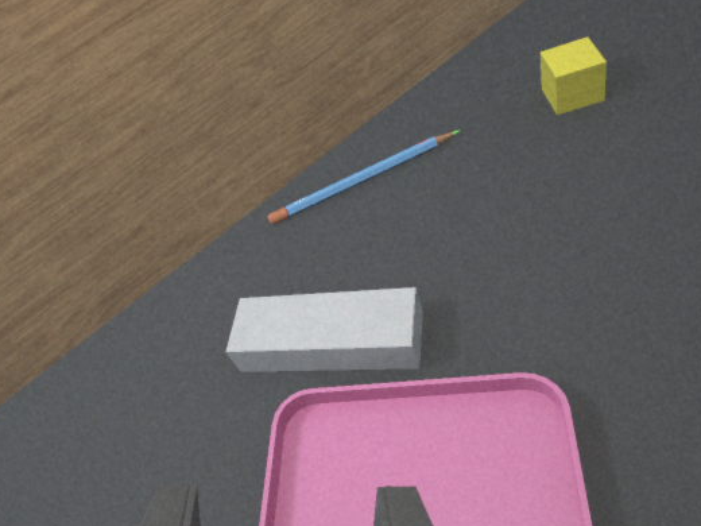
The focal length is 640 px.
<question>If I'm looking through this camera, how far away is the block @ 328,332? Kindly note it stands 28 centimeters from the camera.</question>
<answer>28 centimeters.</answer>
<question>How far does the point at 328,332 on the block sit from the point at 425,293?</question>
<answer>It comes to 5.3 centimeters.</answer>
